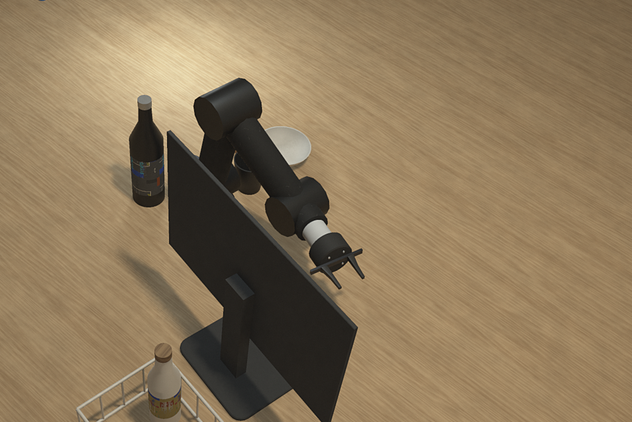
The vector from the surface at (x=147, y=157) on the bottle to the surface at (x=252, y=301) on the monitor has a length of 0.51m.
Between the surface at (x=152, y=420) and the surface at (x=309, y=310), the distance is 0.45m.
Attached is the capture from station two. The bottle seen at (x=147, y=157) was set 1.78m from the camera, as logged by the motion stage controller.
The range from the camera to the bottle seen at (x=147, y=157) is 1.78m.
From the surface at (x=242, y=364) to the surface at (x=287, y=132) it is 0.73m.
